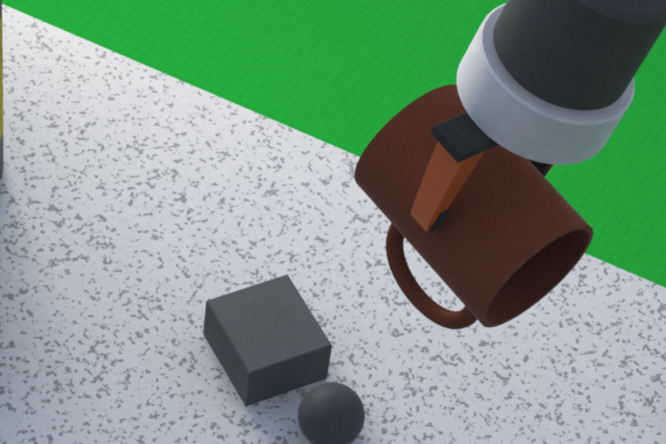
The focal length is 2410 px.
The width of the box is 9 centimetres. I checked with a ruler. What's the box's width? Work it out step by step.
Physical size = 9.0 cm (as stated)
There's nothing to calculate: the width is 9.0 cm.
